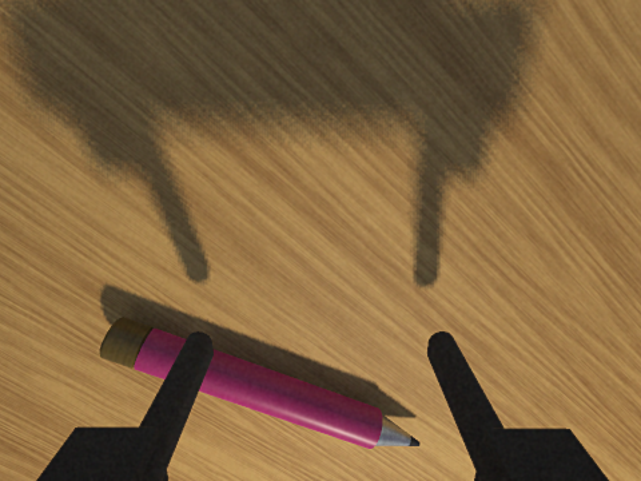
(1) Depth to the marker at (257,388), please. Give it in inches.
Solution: 5.2 inches
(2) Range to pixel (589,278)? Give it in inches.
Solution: 5 inches
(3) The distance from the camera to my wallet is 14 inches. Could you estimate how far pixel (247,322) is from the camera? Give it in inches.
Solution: 5.4 inches
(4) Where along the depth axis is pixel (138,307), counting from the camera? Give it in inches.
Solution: 5.3 inches
